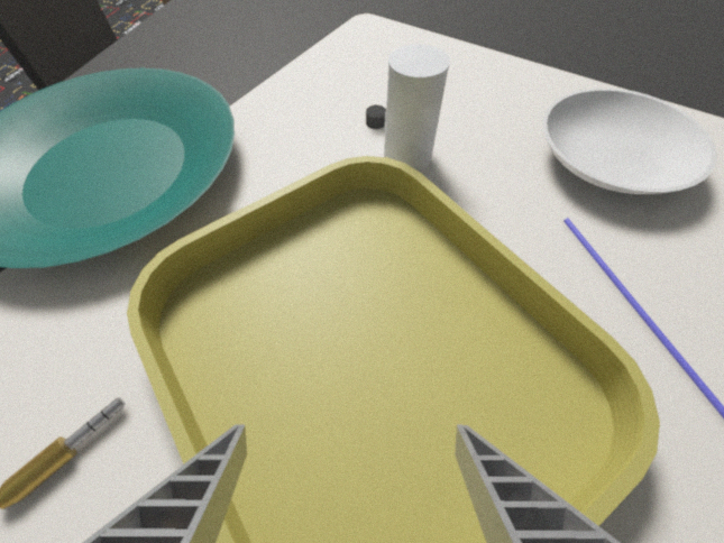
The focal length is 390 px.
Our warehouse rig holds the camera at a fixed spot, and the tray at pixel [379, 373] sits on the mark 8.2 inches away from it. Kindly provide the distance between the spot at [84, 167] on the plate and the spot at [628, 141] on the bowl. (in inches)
16.7
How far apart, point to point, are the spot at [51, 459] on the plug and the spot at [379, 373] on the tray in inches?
6.4
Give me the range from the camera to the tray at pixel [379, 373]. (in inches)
8.2
